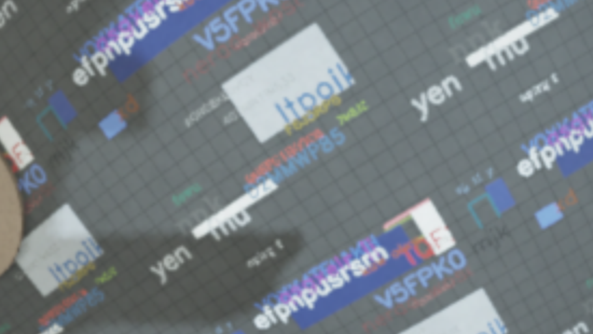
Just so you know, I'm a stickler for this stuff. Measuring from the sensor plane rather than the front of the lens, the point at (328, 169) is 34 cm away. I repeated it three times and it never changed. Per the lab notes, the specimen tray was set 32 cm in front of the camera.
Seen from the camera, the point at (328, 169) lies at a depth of 34 cm.
